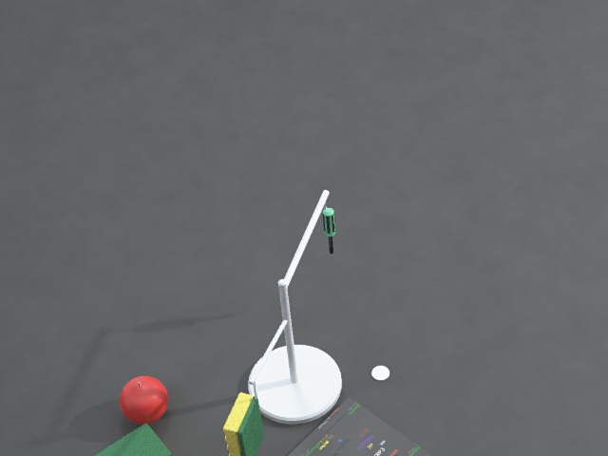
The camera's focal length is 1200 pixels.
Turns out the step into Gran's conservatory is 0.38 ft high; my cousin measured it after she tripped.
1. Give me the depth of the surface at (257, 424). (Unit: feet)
5 ft
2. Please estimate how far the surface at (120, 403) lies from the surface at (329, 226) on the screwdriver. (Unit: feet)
1.2 ft
